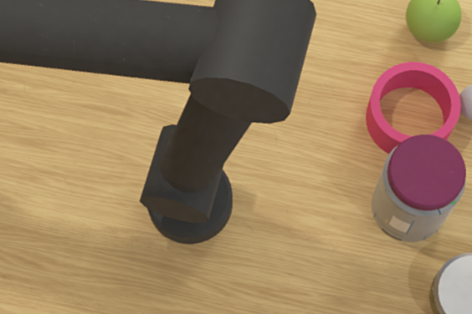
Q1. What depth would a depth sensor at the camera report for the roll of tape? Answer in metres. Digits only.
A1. 1.109

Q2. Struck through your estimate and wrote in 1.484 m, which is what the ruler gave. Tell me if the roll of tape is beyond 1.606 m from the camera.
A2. no

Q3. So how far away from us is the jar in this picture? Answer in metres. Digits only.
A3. 1.282

